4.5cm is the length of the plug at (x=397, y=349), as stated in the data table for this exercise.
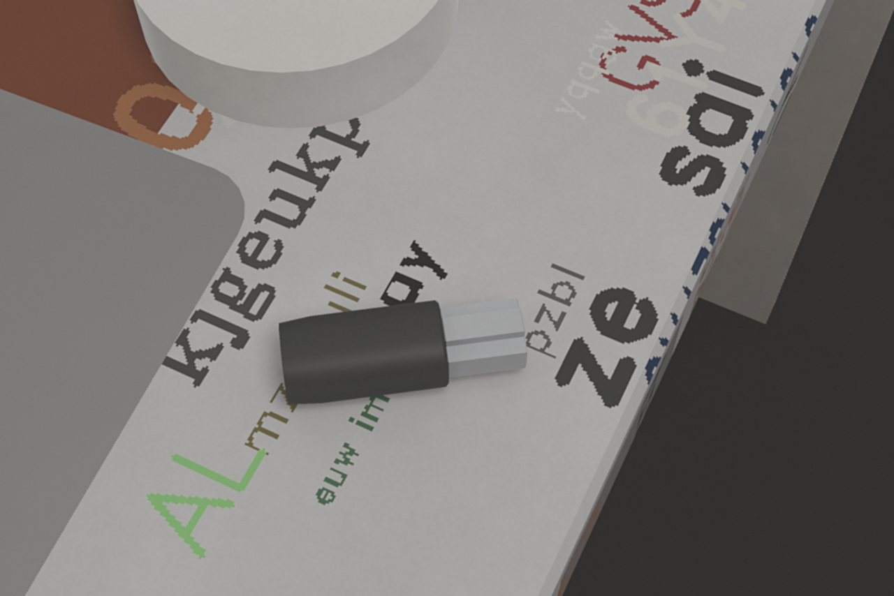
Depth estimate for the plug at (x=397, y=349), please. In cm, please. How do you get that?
Actual size ≈ 4.5 cm (given)
Edges: (282, 363), (525, 332)
Size in pixels = √((525 − 282)² + (363 − 332)²) = 245 px
Focal length ≈ 1430 px
Depth = focal length × actual size ÷ size in pixels = 1430 × 4.5 ÷ 245 = 26.3 cm
